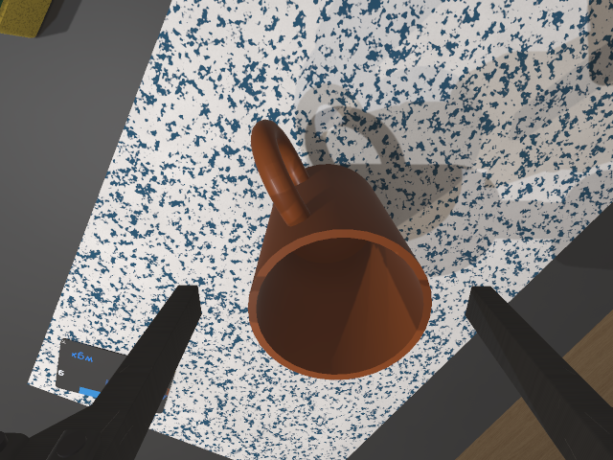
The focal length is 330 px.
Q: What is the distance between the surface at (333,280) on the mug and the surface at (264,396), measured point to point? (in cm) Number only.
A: 13.9
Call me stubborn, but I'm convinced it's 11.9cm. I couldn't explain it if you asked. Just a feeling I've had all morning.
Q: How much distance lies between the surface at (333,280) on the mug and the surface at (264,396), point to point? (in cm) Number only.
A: 13.9
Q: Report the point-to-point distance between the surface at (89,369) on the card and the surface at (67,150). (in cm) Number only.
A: 17.1
